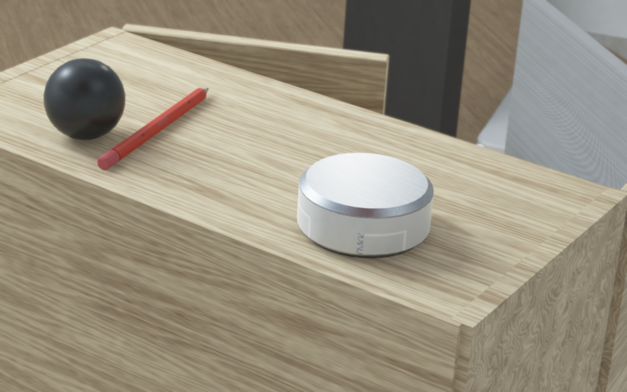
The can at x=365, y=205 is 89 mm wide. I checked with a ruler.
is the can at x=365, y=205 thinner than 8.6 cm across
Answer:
No.
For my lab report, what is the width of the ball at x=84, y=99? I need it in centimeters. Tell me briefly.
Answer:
The width of the ball at x=84, y=99 is 5.9 cm.
